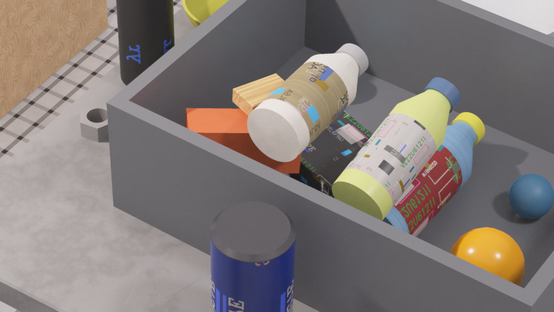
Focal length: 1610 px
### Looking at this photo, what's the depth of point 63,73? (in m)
3.05 m

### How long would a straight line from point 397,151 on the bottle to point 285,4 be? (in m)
0.28 m

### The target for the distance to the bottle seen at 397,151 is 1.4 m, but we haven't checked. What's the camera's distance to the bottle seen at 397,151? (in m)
1.31 m

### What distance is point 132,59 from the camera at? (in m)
1.52 m

